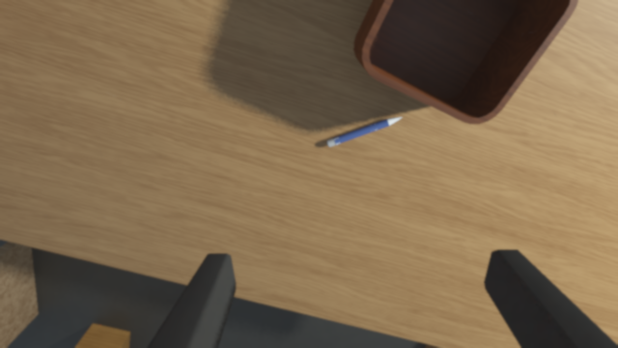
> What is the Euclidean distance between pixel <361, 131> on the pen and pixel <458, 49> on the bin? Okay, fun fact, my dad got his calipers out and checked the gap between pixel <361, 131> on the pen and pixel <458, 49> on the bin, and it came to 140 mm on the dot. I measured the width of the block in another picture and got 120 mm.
It's 140 mm.
